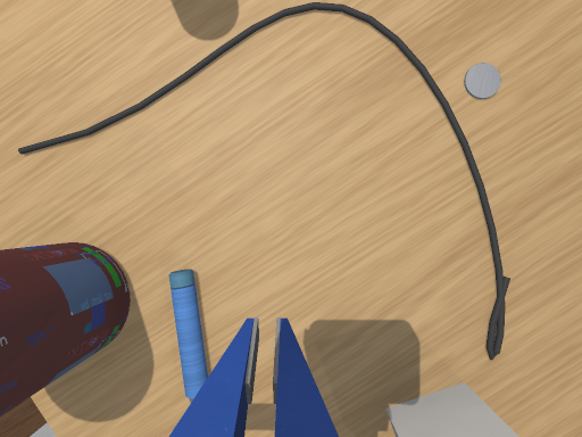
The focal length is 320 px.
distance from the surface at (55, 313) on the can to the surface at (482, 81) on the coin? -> 271 mm
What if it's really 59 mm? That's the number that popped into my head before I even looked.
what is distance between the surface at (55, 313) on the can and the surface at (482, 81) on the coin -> 271 mm
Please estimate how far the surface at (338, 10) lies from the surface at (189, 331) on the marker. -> 224 mm
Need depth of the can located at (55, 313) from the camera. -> 147 mm
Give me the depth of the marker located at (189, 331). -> 200 mm
